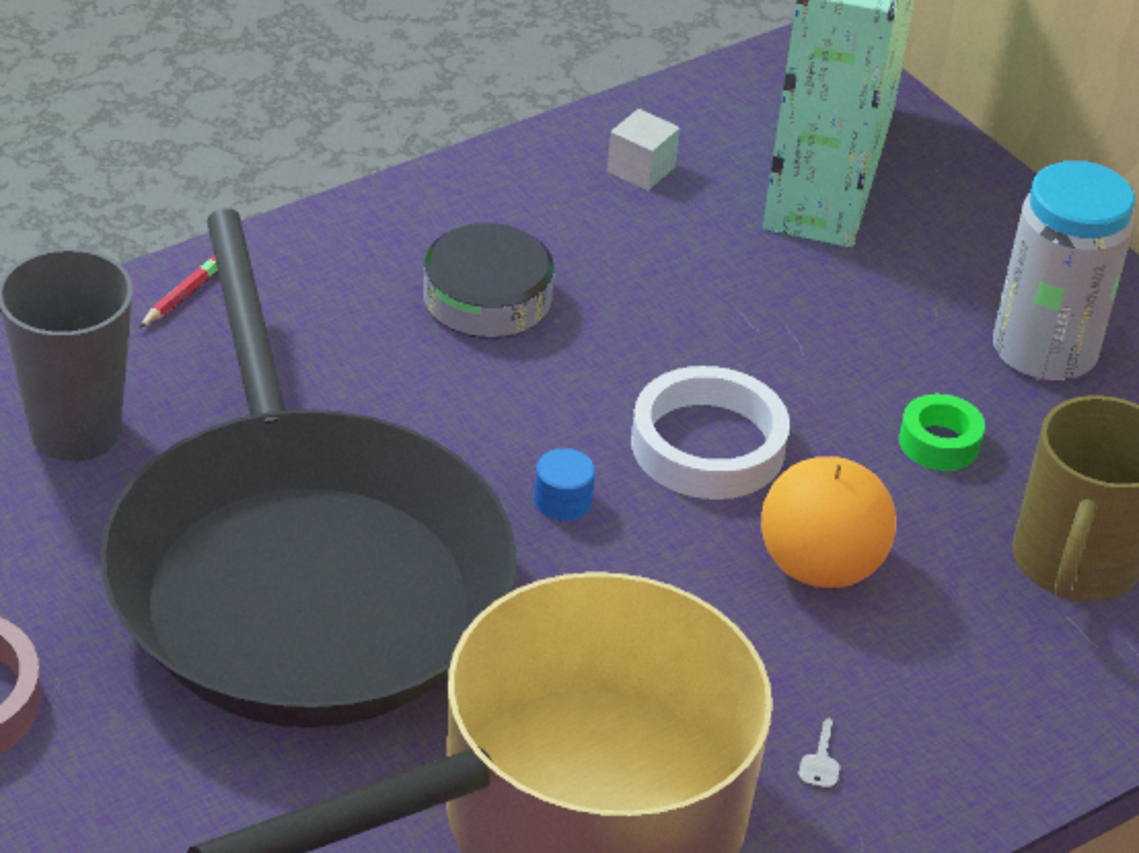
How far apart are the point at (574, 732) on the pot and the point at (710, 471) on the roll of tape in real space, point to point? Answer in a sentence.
Taking depth into account, the point at (574, 732) on the pot and the point at (710, 471) on the roll of tape are 0.7ft apart.

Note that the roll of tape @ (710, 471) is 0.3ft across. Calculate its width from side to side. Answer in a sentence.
Edge to edge, the roll of tape @ (710, 471) spans 0.3ft.

